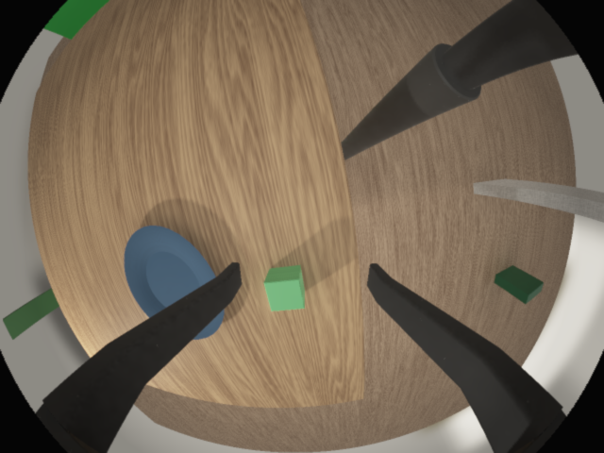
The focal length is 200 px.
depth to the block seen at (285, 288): 19.8 cm
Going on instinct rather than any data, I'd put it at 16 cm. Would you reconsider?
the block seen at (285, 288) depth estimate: 19.8 cm
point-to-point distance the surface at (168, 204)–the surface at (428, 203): 130.5 cm
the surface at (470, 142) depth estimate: 98.2 cm
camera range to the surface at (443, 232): 113 cm
